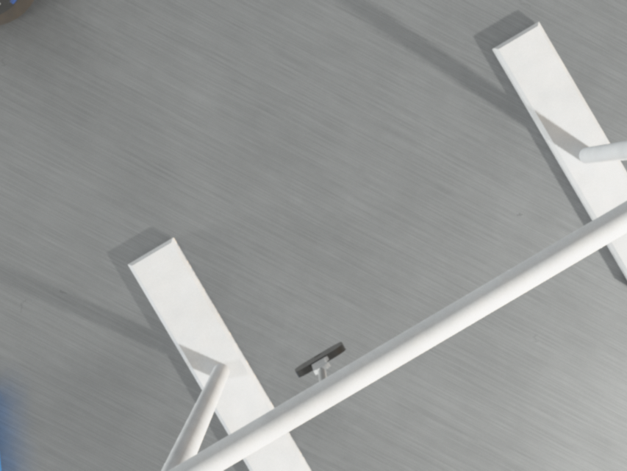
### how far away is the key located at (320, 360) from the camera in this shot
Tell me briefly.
Approximately 73.9 centimeters.

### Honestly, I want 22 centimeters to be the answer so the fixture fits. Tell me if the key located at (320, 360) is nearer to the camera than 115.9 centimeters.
Yes.

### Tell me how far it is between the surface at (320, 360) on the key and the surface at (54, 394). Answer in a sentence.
I get 35 centimeters.

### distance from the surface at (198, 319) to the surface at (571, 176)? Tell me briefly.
22.9 centimeters or so.

